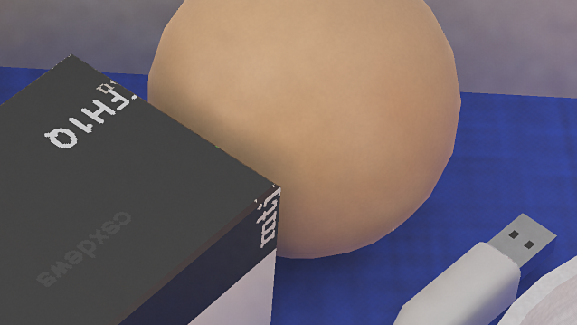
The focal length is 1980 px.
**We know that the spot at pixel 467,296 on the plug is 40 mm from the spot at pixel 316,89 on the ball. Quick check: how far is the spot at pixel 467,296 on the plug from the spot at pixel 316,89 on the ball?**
40 mm

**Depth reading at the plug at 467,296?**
284 mm

